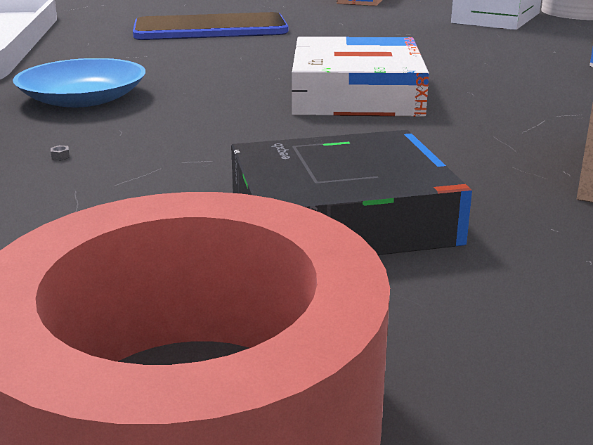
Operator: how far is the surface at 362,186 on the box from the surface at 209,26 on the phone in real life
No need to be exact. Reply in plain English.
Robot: Around 41 centimeters.
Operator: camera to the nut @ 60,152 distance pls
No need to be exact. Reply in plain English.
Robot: I'd estimate 41 centimeters.
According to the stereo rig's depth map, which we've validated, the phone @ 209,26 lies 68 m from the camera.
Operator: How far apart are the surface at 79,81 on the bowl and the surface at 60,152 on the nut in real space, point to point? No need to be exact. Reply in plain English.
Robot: It's about 14 centimeters.
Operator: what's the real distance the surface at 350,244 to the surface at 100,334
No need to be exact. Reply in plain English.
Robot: 9 centimeters
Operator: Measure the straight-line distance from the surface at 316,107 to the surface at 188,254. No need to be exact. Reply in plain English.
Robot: Somewhere around 25 centimeters.
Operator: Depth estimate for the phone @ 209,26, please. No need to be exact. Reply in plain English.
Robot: Roughly 68 centimeters. The 68 m figure must have the wrong number or unit.
